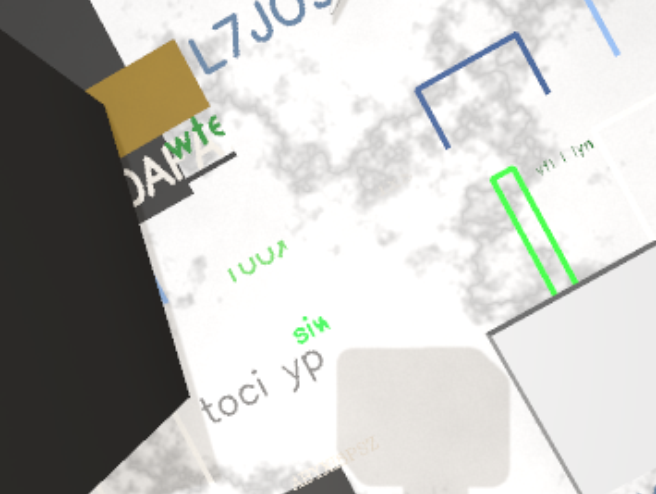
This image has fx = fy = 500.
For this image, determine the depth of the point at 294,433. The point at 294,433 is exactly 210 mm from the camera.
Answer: 210 mm.
